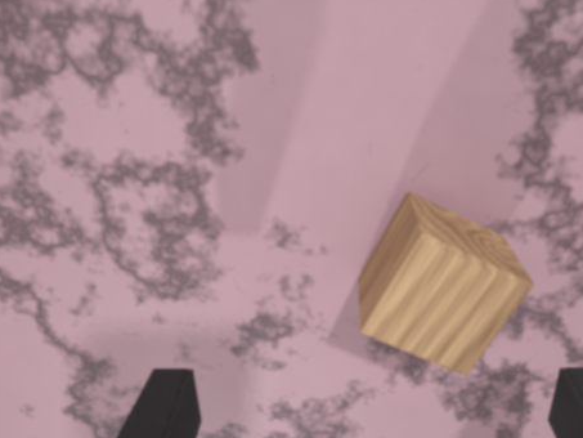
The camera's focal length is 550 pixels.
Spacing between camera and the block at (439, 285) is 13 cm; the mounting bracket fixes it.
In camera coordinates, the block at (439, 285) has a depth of 13 cm.
